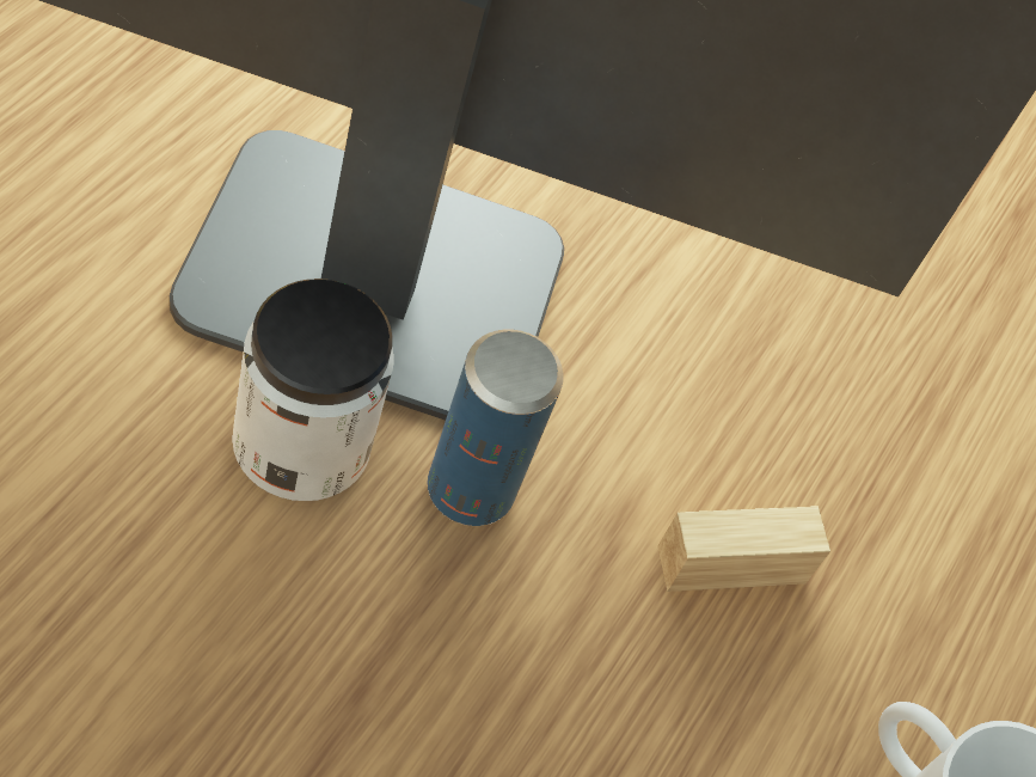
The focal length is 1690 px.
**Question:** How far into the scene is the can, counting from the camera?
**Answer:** 89.1 centimetres

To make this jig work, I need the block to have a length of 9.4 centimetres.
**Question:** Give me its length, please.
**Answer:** 9.7 centimetres

